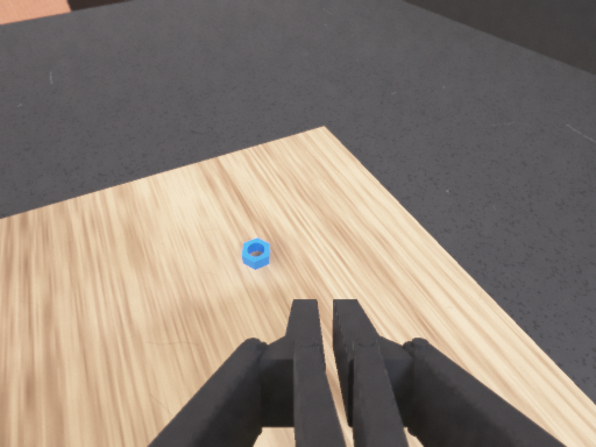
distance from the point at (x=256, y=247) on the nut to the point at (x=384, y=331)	89 mm
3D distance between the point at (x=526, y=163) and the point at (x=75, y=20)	559 mm
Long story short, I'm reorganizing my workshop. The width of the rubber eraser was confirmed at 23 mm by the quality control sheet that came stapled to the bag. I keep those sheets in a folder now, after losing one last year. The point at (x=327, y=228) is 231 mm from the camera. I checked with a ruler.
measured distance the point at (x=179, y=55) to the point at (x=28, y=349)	340 mm
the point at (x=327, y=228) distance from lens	231 mm
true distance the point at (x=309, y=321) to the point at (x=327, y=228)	120 mm
